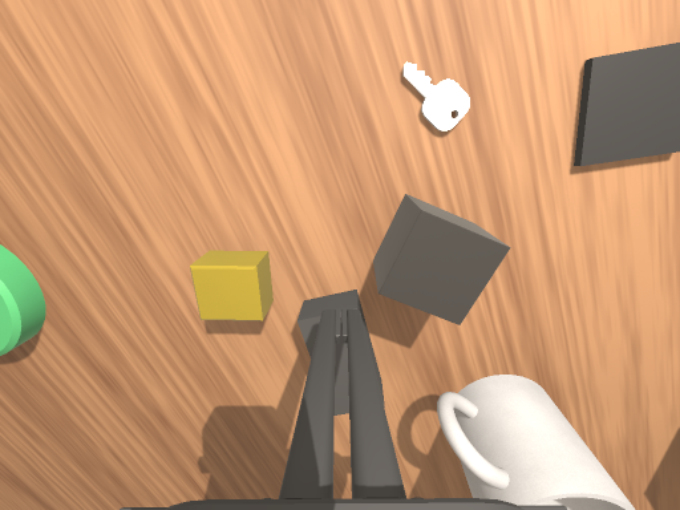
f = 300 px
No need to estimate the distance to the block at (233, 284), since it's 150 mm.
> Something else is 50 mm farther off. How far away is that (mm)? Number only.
200
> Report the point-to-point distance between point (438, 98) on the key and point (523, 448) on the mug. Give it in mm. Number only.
172
